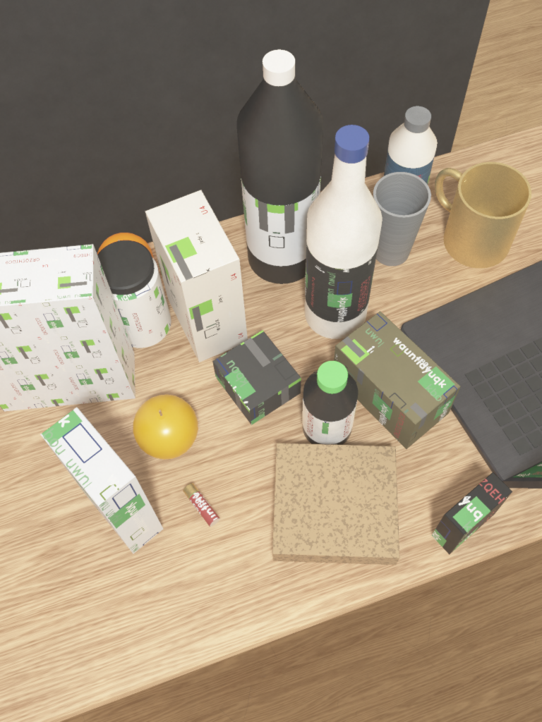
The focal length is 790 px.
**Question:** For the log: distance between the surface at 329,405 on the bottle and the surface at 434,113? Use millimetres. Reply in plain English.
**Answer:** Approximately 848 millimetres.

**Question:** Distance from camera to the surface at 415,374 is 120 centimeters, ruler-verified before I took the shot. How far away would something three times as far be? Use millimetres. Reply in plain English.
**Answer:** Going by the figure you gave, it's 3600 millimetres.

